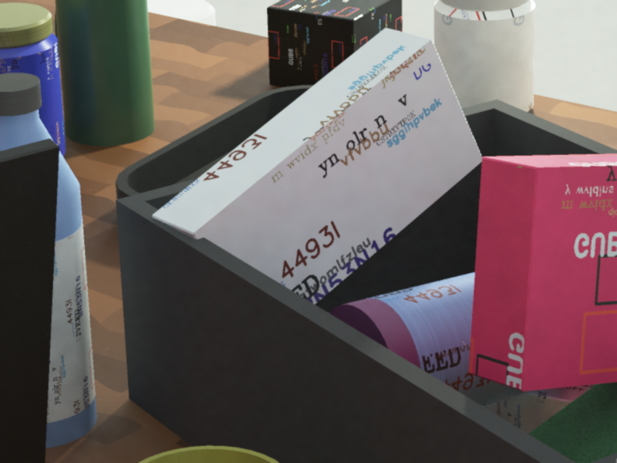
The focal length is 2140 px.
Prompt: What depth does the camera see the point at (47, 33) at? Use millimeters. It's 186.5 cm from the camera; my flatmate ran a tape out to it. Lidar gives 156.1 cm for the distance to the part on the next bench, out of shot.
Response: 1865 mm.

